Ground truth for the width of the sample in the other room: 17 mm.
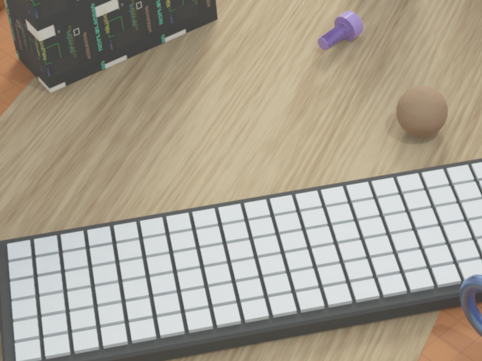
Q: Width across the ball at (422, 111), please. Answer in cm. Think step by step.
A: Depth ~ 107.0 cm
Endpoints: (396, 111), (447, 111)
Apparent span = 447 - 396 = 51 px
Focal length ~ 1410 px
Physical span = depth * apparent span / focal length = 107.0 * 51 / 1410 = 3.9 cm
